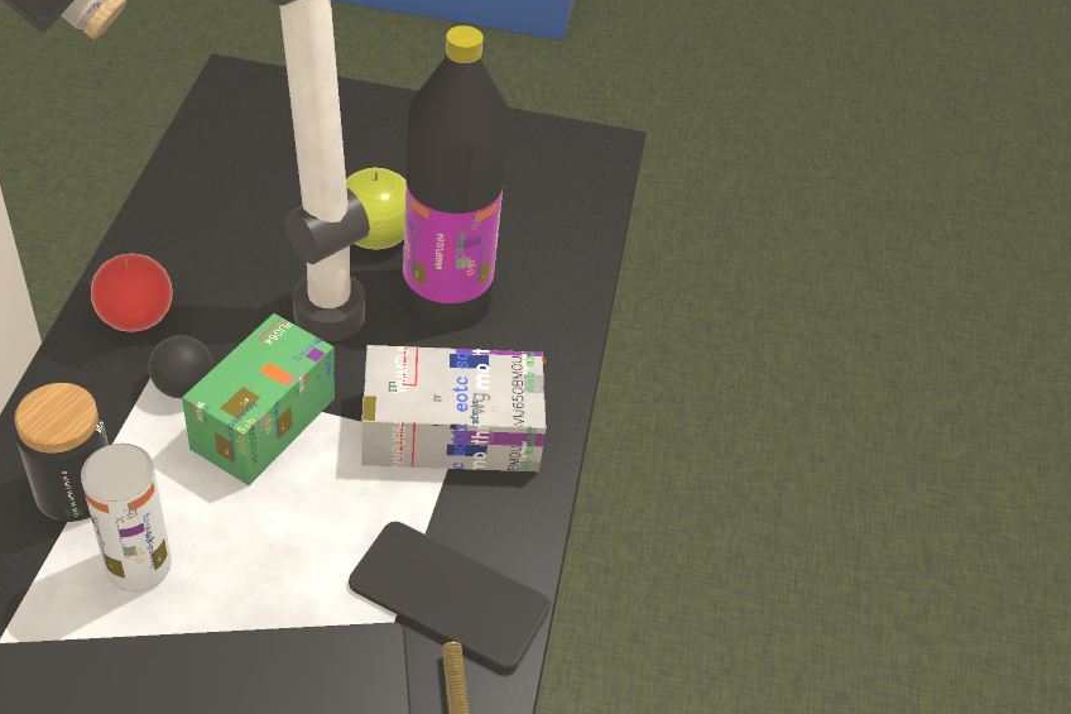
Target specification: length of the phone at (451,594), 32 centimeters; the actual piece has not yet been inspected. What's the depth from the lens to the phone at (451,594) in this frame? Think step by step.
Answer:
Physical size ≈ 15.4 cm
Edge pixels: (367, 550), (533, 637)
Apparent size = √((533 − 367)² + (637 − 550)²) = 187 px
Focal length ≈ 1330 px
Depth = focal length × physical size ÷ apparent size = 1330 × 15.4 ÷ 187 = 109.5 cm
